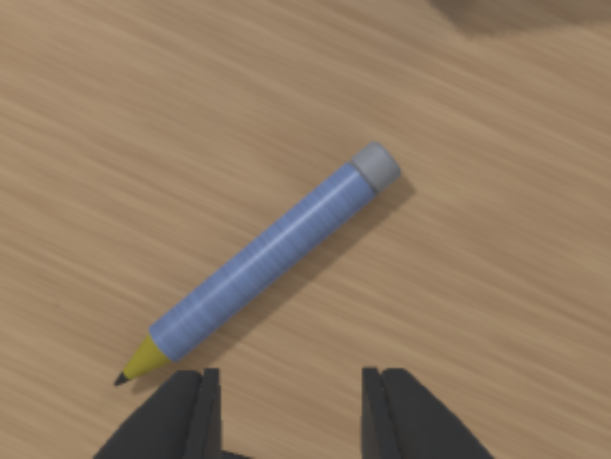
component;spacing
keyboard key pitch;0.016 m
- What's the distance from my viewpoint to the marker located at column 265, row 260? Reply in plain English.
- Estimated at 0.183 m.
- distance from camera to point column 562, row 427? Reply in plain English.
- It's about 0.198 m away.
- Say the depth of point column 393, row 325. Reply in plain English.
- Roughly 0.197 m from the viewpoint.
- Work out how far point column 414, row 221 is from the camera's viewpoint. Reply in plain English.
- I'd estimate 0.195 m.
